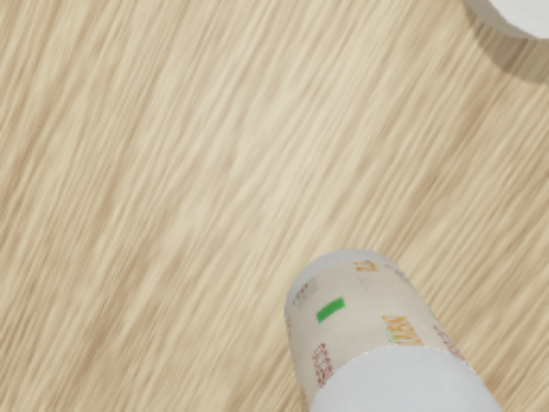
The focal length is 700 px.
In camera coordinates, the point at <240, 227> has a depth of 25.5 cm.
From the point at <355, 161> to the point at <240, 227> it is 4.6 cm.
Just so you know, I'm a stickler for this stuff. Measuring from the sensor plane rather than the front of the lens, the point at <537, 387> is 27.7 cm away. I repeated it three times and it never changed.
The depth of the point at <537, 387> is 27.7 cm.
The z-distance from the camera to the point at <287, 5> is 23.9 cm.
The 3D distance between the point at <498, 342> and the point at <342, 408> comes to 13 cm.
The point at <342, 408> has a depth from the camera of 16.2 cm.
